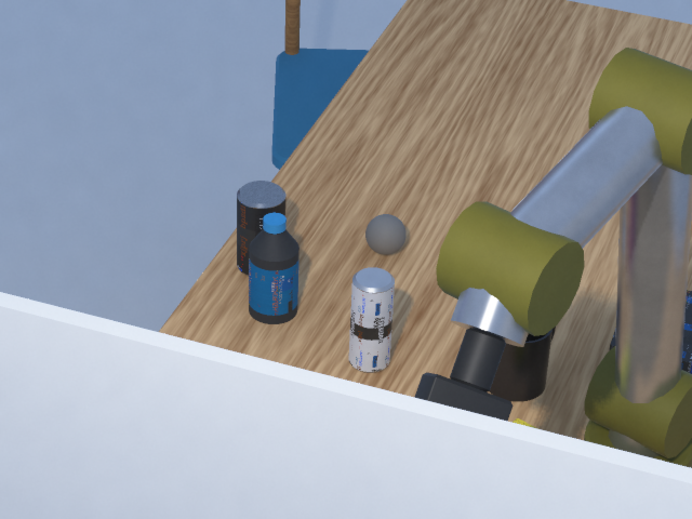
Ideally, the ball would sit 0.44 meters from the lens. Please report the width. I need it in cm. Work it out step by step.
Depth ≈ 261.8 cm
Edge pixels: (366, 234), (406, 234)
Size in pixels = 406 - 366 = 40 px
Focal length ≈ 1890 px
True size = depth * size in pixels / focal length = 261.8 * 40 / 1890 = 5.5 cm
